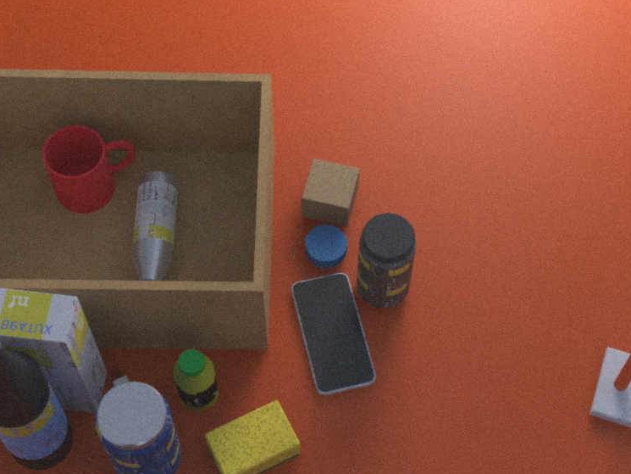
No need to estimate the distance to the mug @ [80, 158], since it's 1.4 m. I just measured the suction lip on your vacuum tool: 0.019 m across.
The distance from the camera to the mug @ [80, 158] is 1.4 m.
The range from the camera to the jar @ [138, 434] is 1.1 m.
